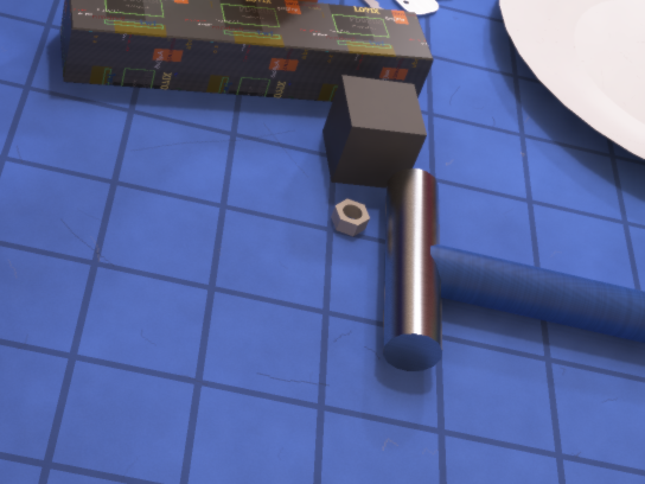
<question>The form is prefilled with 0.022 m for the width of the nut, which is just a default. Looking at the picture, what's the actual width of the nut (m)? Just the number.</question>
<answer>0.017</answer>
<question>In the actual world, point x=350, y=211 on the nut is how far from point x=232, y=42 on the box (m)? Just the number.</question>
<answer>0.11</answer>
